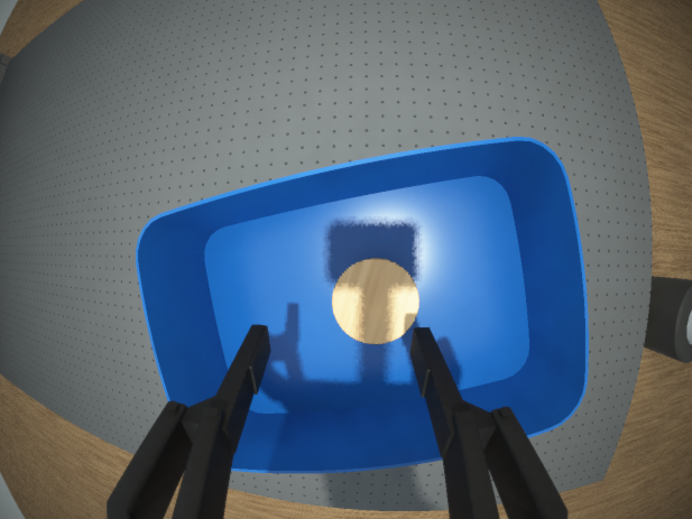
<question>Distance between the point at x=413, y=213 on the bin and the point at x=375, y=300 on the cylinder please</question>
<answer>Approximately 7.7 centimetres.</answer>
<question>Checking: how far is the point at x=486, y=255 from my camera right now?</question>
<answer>Approximately 22.3 centimetres.</answer>
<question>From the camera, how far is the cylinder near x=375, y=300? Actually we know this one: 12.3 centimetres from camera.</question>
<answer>12.3 centimetres.</answer>
